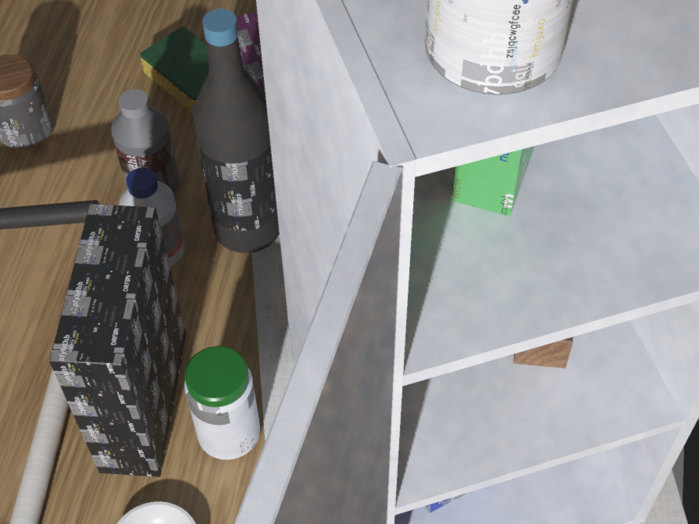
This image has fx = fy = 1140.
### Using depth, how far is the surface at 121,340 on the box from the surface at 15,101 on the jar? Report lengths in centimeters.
~45.4 centimeters

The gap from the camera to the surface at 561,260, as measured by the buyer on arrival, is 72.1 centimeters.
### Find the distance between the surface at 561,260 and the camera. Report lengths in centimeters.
72.1 centimeters

